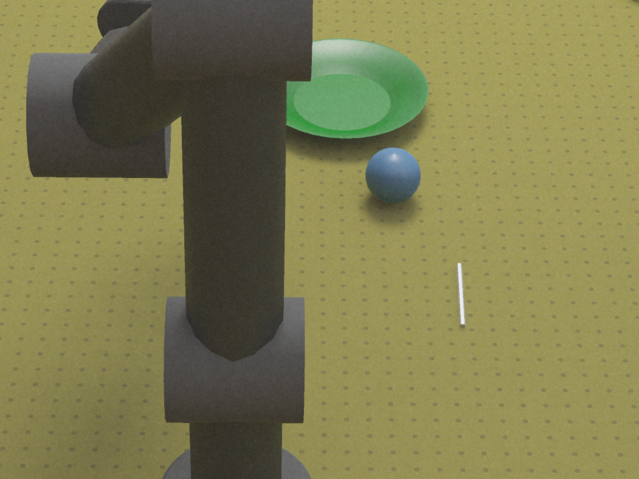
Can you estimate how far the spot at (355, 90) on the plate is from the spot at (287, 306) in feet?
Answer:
2
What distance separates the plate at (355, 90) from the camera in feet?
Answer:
6.4
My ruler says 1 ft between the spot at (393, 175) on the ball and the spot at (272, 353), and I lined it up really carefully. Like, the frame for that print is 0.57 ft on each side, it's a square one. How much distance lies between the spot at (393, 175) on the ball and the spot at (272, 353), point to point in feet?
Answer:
1
